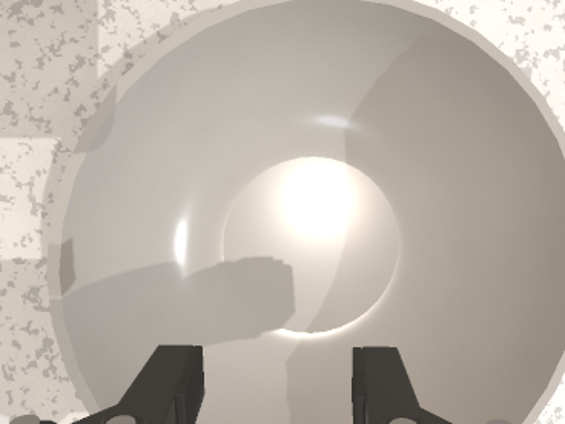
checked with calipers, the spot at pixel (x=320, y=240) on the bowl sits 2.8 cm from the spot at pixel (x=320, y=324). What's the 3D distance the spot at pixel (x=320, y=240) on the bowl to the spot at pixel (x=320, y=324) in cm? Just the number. 2.8
